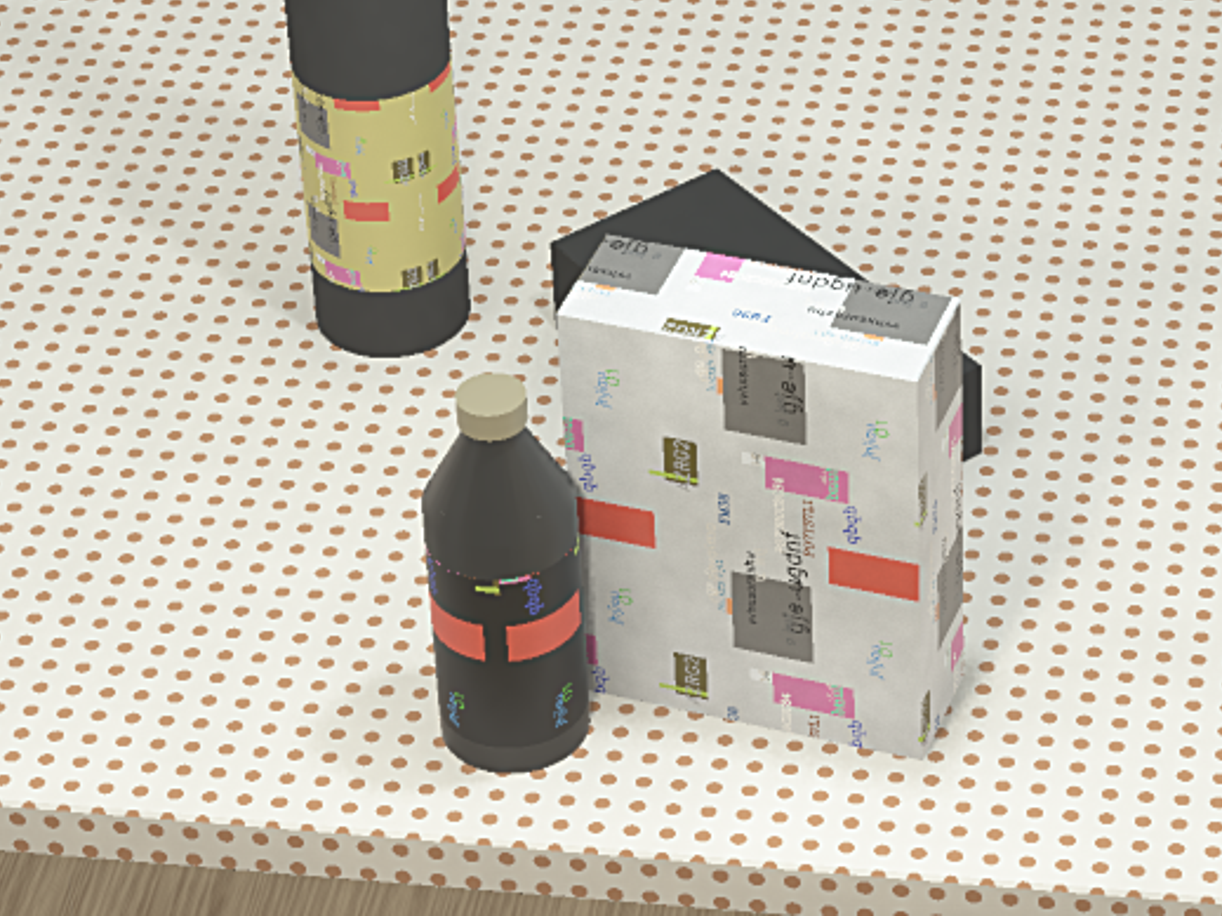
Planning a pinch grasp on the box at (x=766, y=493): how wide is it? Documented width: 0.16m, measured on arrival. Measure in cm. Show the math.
Physical size ≈ 16.0 cm (your figure)
There's nothing to calculate: the width is 16.0 cm.
